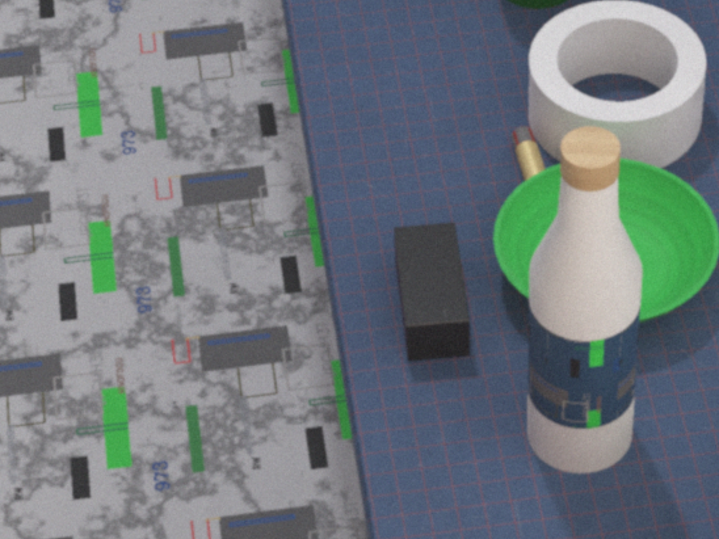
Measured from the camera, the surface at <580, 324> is 1.38 m away.
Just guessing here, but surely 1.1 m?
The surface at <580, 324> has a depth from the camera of 1.38 m.
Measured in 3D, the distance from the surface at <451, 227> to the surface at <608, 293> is 0.21 m.
